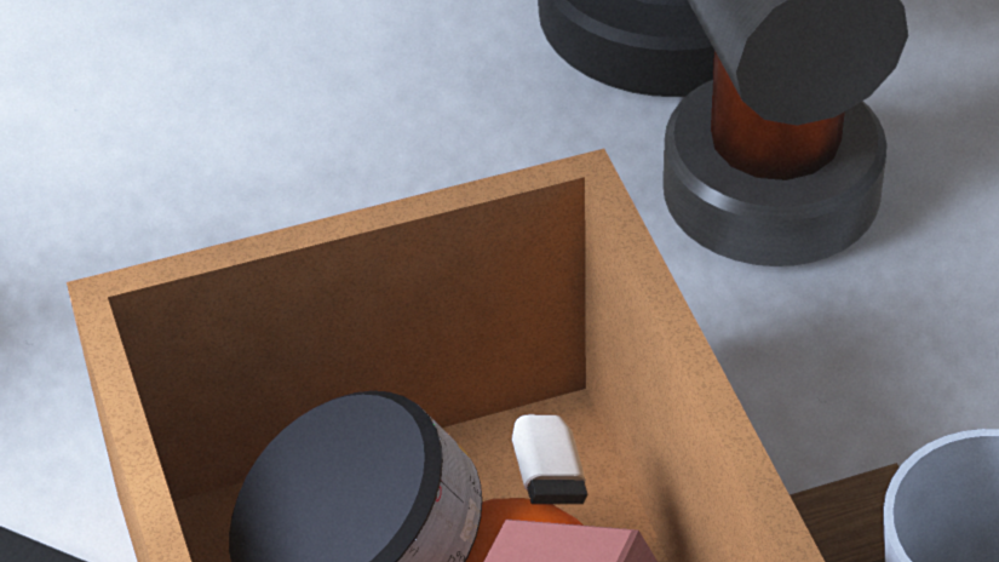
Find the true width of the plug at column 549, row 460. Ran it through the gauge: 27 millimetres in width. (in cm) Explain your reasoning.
Real size ≈ 2.7 cm (given)
There's nothing to calculate: the width is 2.7 cm.
